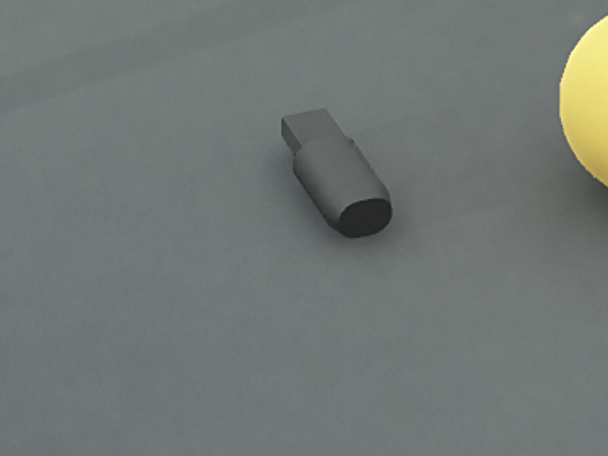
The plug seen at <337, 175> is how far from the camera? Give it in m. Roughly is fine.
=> 1.6 meters
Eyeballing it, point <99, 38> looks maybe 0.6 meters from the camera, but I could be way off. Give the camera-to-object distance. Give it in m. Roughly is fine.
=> 1.7 meters
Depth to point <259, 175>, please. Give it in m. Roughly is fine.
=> 1.6 meters
